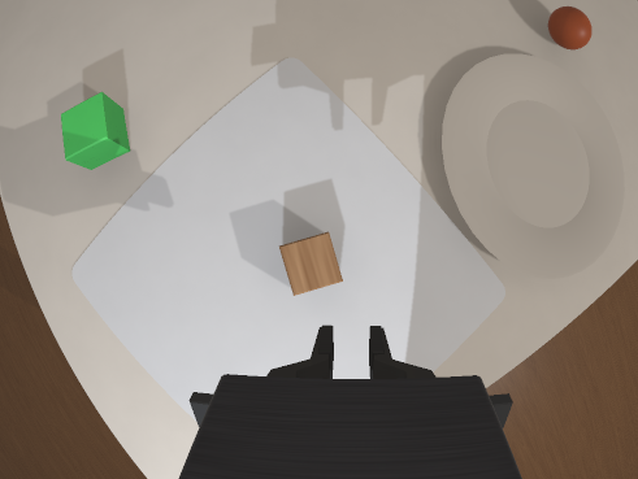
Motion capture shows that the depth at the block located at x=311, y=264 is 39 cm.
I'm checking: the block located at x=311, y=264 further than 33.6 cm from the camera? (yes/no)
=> Yes.
